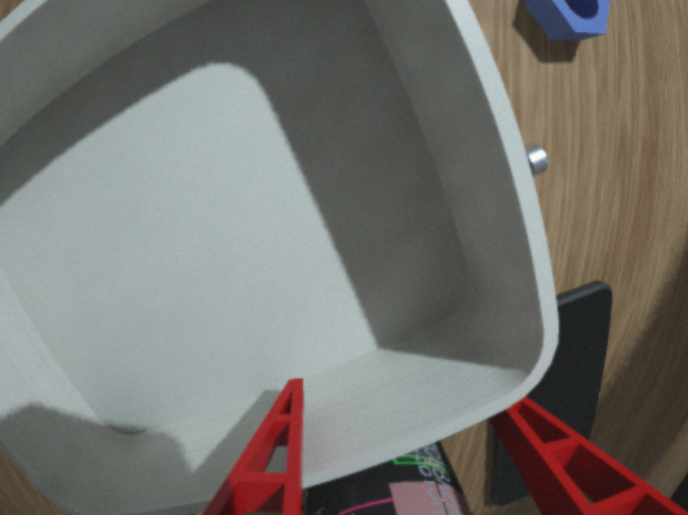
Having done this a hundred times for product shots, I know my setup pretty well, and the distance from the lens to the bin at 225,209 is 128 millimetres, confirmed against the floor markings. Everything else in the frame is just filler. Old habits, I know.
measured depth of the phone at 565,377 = 164 millimetres
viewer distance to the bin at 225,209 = 128 millimetres
